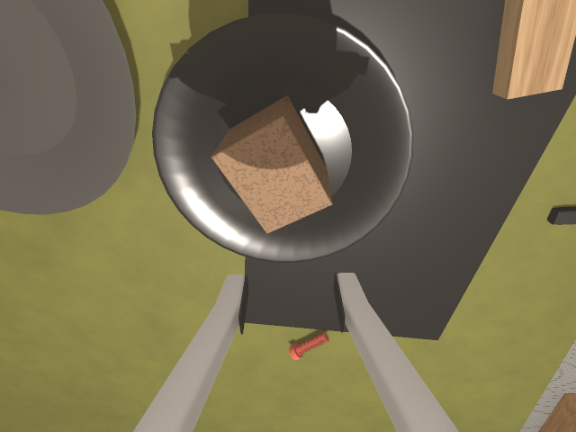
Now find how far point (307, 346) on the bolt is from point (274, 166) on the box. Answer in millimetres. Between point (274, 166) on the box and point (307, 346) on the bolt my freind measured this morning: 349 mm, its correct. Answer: 349 mm
